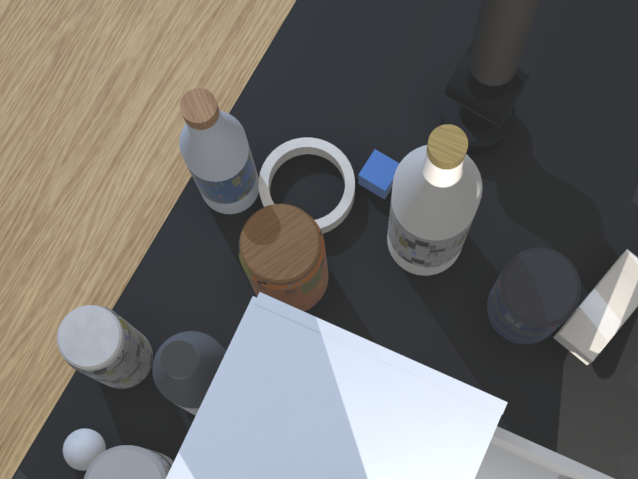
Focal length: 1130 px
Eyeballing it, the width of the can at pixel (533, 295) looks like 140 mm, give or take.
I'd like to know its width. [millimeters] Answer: 71
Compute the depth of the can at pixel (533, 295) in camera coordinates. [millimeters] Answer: 1015
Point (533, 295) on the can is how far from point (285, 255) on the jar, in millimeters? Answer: 226
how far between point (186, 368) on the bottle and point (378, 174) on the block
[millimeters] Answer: 316
